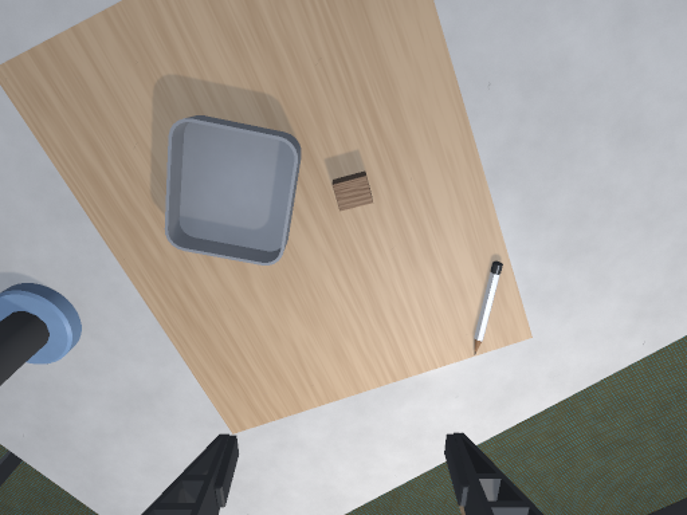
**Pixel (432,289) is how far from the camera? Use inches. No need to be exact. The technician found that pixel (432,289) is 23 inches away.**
23 inches

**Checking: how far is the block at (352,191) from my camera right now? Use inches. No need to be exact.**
20 inches

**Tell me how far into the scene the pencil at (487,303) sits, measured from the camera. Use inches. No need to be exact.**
23 inches

